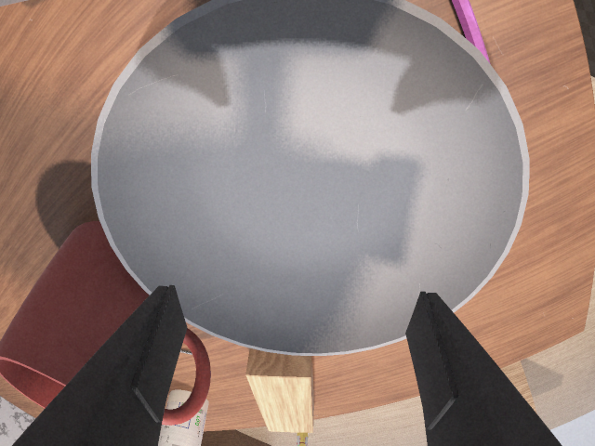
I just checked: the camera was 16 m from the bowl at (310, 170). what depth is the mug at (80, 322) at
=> approx. 13.4 cm
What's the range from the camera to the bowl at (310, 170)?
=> 16 m can't be right. It looks like about 15.5 cm.
